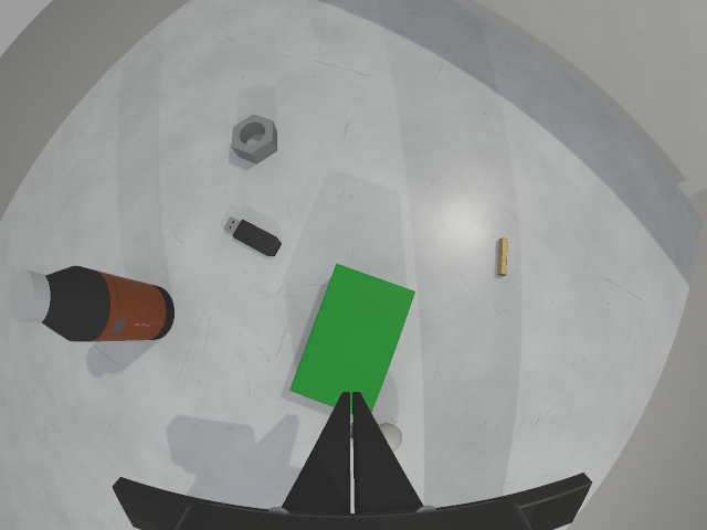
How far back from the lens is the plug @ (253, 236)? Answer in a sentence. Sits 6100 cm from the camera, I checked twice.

About 26 cm, going by the photo. Is 6100 cm a typo?

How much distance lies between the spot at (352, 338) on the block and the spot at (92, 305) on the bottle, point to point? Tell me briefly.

Around 18 cm.

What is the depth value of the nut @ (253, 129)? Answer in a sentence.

Its depth is about 28 cm.

